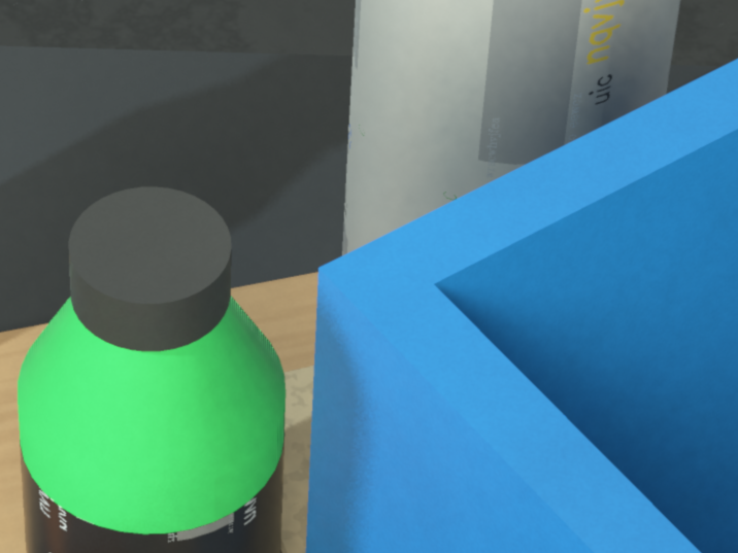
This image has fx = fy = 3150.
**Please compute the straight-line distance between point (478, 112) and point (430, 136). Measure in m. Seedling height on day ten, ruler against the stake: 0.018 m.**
about 0.015 m

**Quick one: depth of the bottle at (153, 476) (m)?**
about 0.59 m

